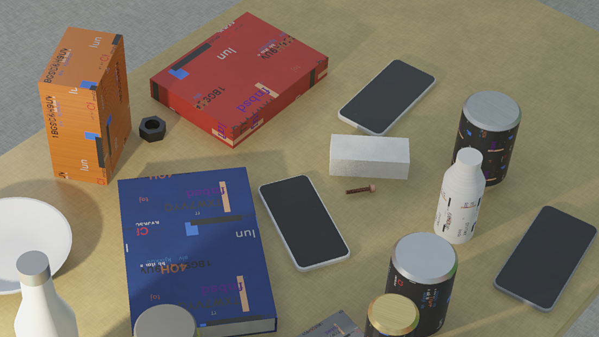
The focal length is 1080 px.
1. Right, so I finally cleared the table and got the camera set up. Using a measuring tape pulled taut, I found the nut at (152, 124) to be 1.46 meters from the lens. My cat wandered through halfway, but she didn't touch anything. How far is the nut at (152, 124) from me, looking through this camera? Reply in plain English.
It's 1.46 meters away.
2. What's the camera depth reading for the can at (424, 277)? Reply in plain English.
The depth is 1.167 meters.
